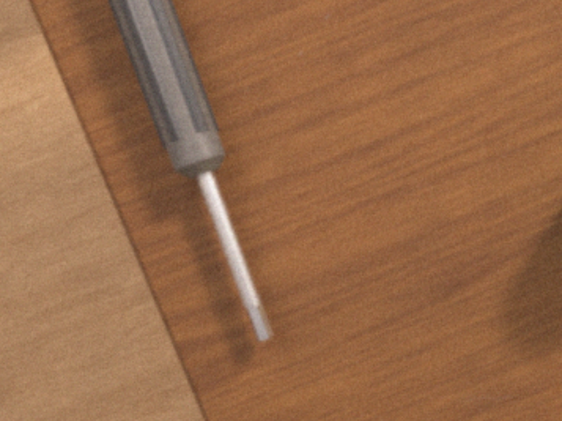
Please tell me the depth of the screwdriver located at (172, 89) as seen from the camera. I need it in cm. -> 15.7 cm
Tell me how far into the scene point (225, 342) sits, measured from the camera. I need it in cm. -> 17.3 cm
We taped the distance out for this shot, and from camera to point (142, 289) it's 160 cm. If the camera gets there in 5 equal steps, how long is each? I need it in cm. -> 32 cm
